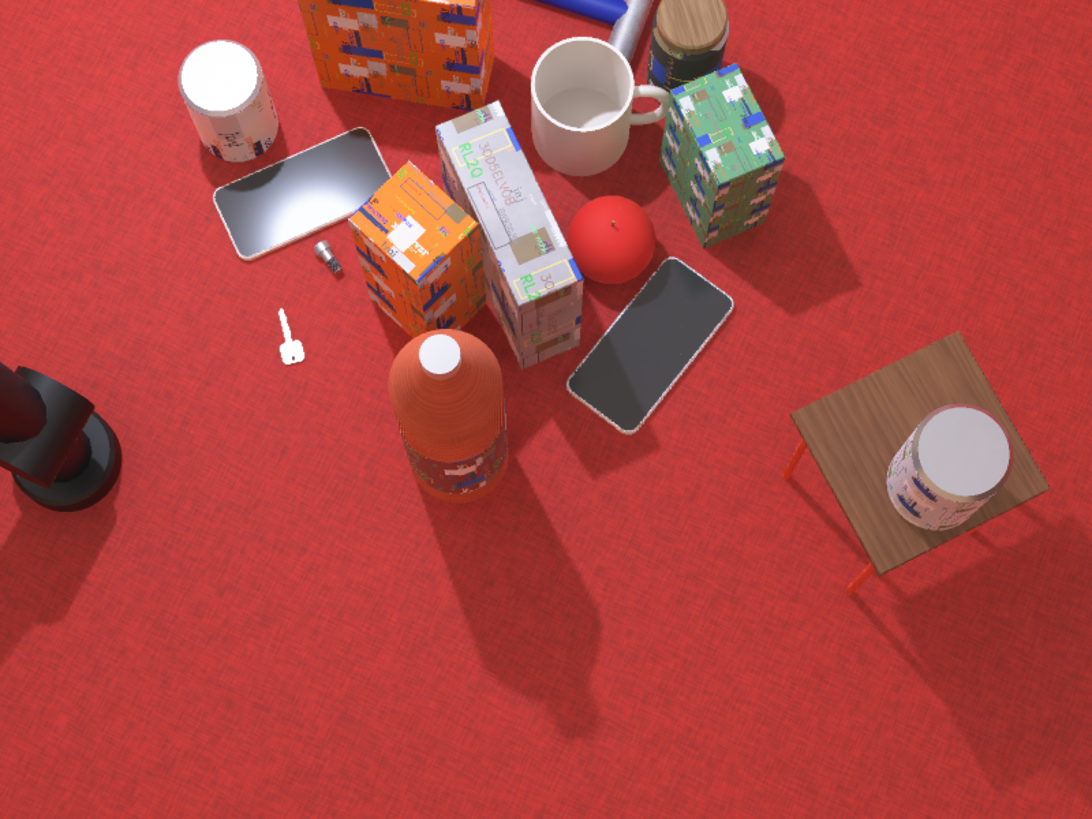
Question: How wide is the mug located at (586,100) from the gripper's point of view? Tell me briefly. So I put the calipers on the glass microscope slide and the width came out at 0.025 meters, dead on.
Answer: Somewhere near 0.12 meters.

